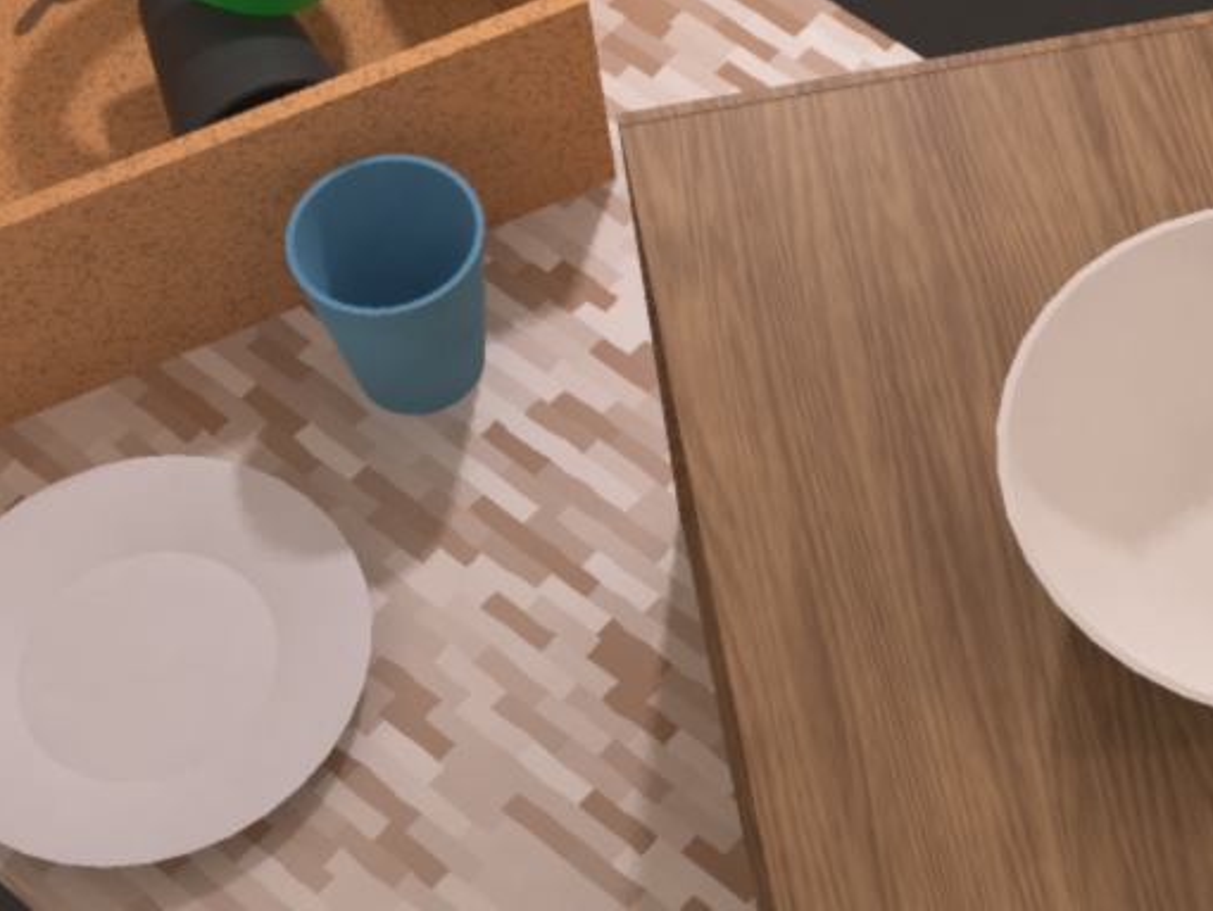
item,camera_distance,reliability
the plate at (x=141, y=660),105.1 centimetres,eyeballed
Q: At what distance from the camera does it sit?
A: 113.1 centimetres
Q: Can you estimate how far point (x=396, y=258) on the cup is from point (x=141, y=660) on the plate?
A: 19.5 centimetres
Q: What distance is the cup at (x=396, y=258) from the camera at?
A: 119.9 centimetres
